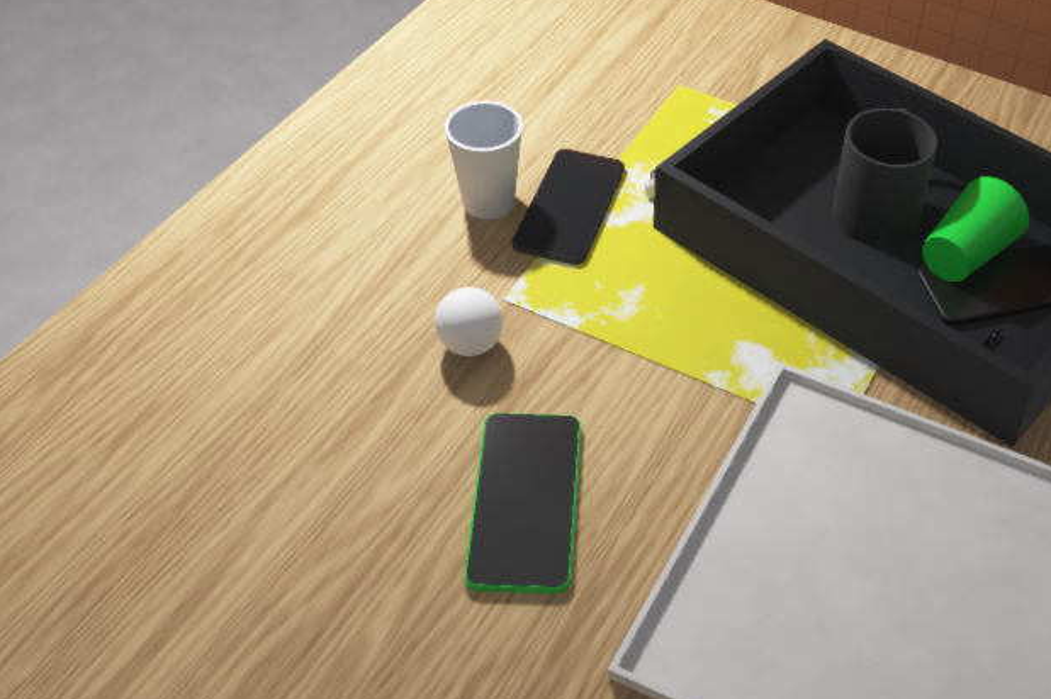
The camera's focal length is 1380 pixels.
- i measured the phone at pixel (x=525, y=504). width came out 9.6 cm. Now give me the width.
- 9.6 cm
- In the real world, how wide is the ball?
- 6.9 cm
